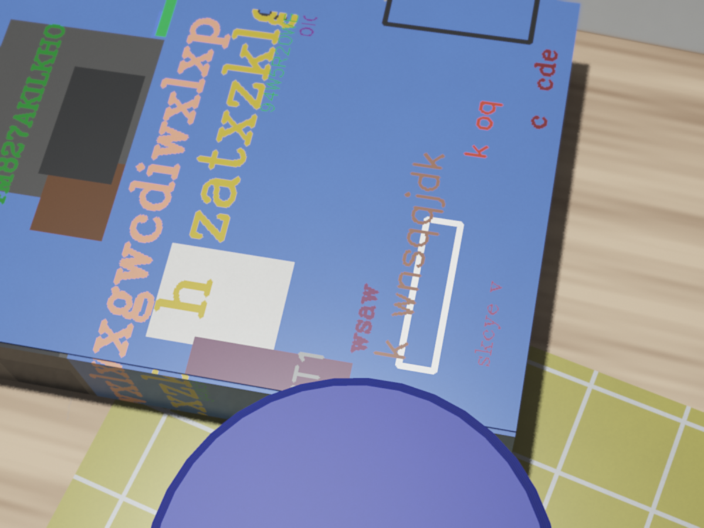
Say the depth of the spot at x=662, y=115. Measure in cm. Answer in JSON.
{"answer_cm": 33.7}
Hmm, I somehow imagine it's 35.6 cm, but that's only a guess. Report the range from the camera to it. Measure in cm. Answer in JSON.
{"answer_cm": 33.7}
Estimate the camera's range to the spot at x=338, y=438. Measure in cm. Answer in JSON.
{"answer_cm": 18.9}
